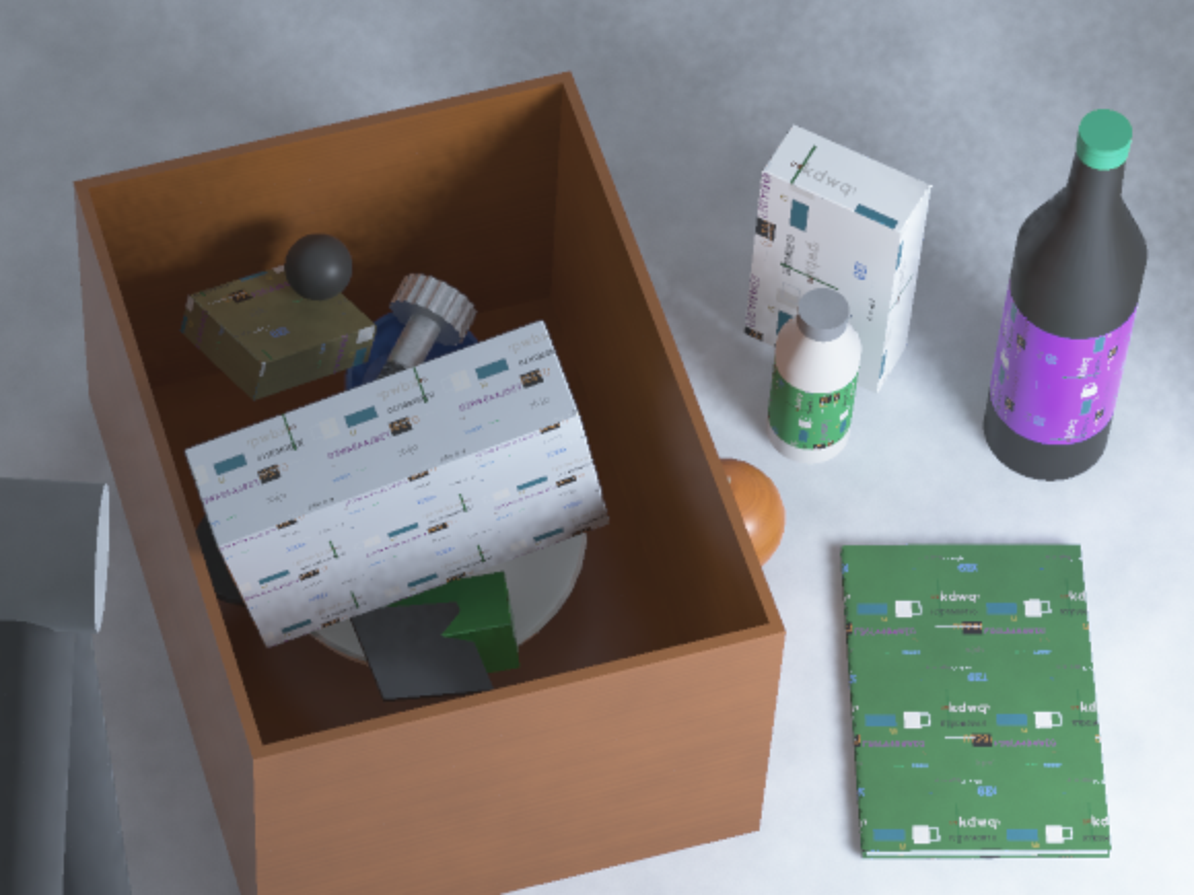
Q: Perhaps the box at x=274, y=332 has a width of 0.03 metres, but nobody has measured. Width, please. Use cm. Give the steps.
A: Distance ≈ 302.8 cm
Edge pixels: (204, 353), (350, 304)
Size in pixels = √((350 - 204)² + (353 - 304)²) = 154 px
Focal length ≈ 5180 px
Real size = distance · size in pixels / focal length = 302.8 · 154 / 5180 = 9.0 cm
